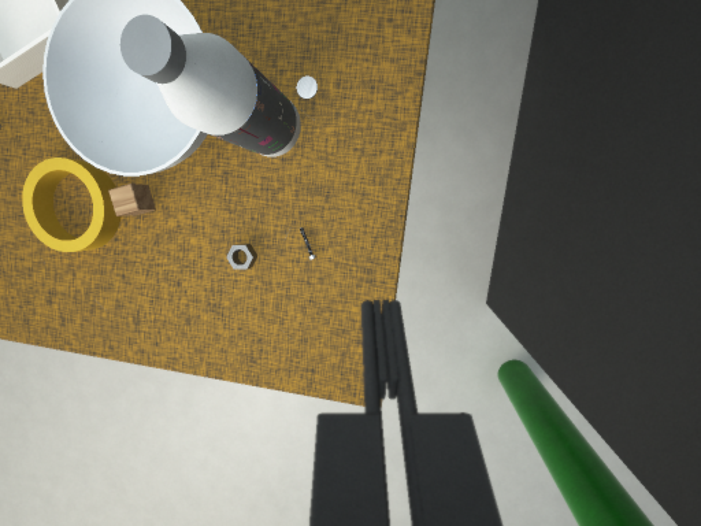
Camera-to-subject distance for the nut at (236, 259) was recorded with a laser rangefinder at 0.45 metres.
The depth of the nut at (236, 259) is 0.45 metres.
